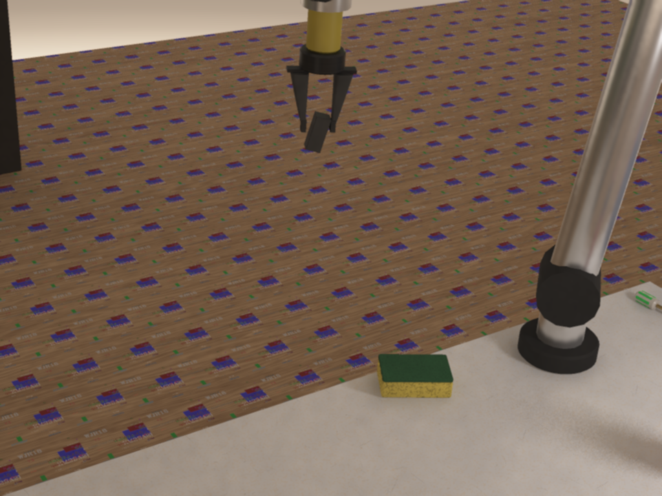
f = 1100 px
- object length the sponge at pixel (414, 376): 0.4 ft
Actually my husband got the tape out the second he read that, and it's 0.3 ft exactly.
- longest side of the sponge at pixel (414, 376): 0.3 ft
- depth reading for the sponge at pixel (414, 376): 4.4 ft
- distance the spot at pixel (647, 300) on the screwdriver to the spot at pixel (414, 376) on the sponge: 1.4 ft
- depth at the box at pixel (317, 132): 4.6 ft
